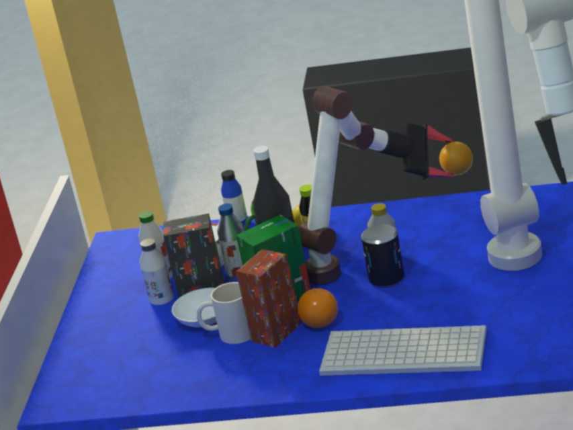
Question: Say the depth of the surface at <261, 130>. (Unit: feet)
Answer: 18.3 feet

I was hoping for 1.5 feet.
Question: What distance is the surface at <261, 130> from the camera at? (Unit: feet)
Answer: 18.3 feet

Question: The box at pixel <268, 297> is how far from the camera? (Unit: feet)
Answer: 9.5 feet

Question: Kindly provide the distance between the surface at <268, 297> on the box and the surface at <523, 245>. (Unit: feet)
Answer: 1.8 feet

